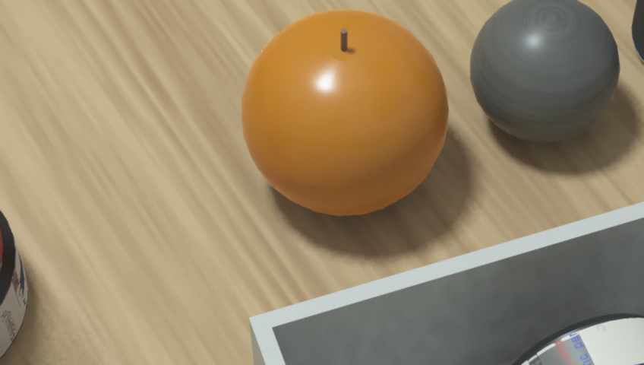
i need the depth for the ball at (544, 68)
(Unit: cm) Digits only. 59.8
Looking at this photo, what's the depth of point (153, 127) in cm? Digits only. 65.1
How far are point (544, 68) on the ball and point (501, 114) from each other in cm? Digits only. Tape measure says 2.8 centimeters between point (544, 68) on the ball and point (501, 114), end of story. 2.8
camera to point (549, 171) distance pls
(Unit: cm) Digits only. 64
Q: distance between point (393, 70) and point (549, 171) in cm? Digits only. 9.6
